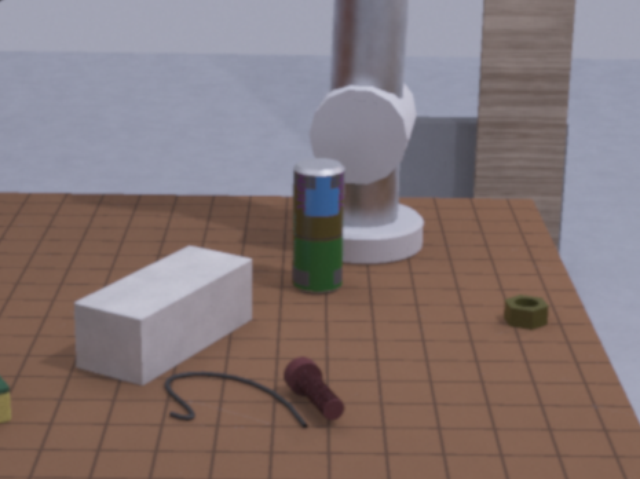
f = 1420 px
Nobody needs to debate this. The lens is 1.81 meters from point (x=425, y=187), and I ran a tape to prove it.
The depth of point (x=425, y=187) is 1.81 meters.
